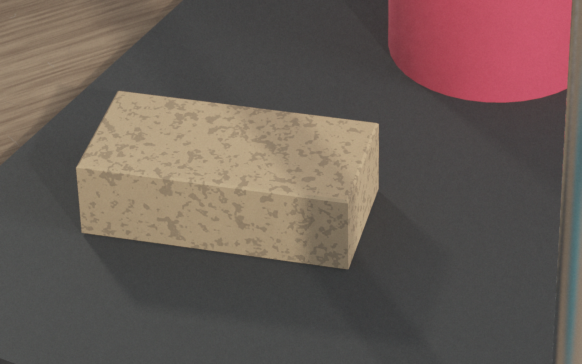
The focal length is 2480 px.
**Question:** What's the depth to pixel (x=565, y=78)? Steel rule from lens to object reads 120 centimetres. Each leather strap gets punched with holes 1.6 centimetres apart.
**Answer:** The stated value is 120 centimetres.

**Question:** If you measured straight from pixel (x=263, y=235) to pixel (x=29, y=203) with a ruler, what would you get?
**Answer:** It comes to 11.8 centimetres.

